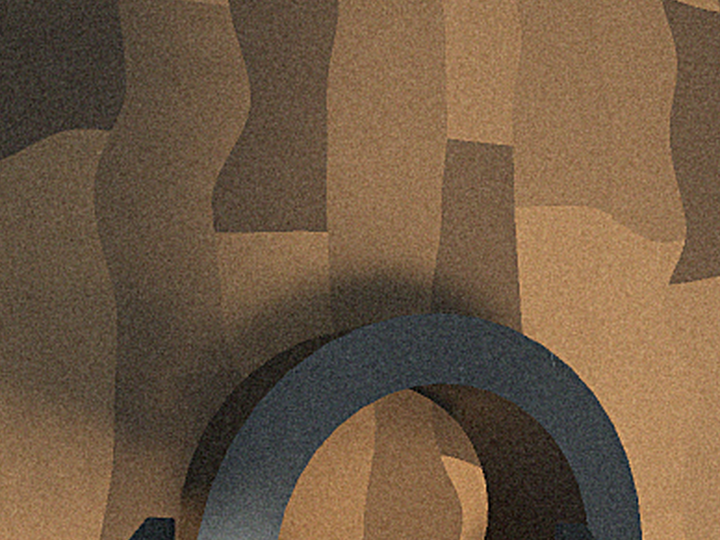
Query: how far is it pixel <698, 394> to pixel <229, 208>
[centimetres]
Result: 17.3 cm
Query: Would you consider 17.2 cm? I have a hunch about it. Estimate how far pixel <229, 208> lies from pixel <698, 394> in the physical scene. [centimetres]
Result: 17.3 cm
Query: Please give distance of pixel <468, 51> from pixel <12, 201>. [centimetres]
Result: 14.2 cm
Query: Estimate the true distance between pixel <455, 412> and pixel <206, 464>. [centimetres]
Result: 7.9 cm
